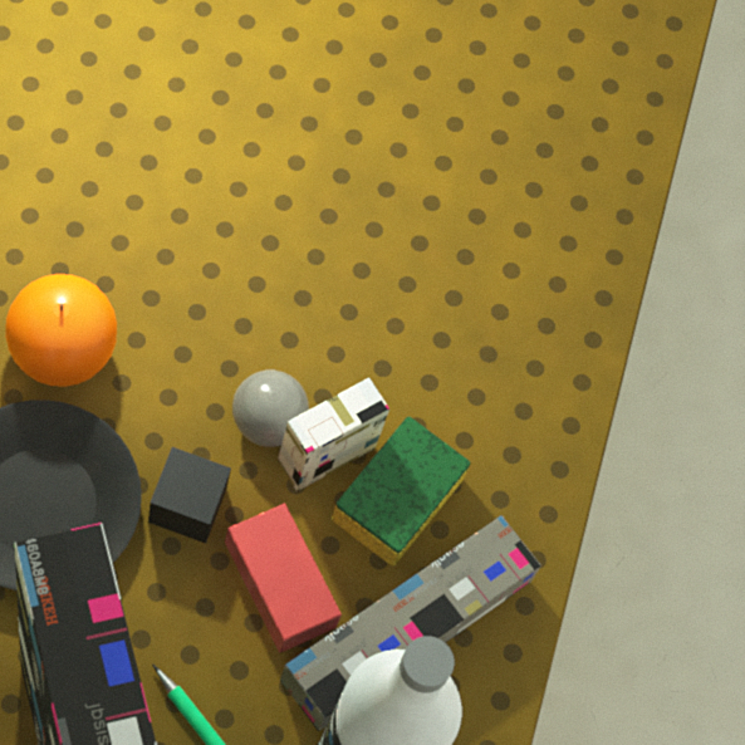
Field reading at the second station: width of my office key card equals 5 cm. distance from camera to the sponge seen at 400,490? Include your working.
Physical size: about 6.0 cm
Edges: (368, 464), (433, 516)
Size in the image = sqrt((433 - 368)^2 + (516 - 464)^2) = 83 px
Focal length: about 2320 px
Distance from the camera = focal length * physical size / size in the image = 2320 * 6.0 / 83 = 167.7 cm
